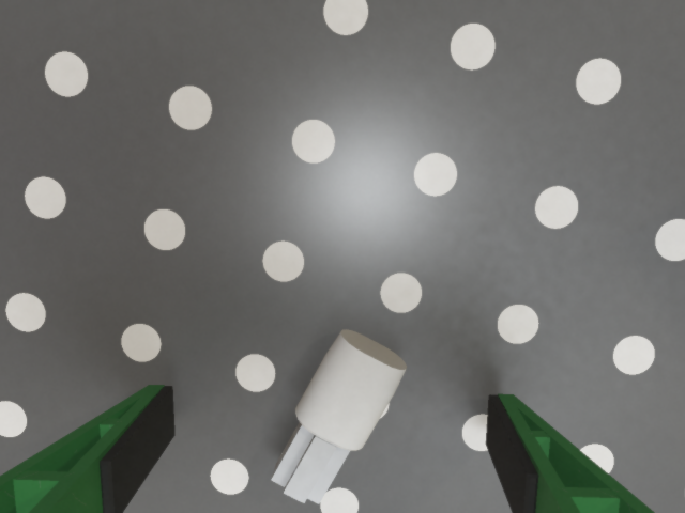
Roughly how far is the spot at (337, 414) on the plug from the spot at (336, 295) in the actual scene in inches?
1 in.

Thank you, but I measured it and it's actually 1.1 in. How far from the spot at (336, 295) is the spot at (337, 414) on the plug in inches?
1.1 in.

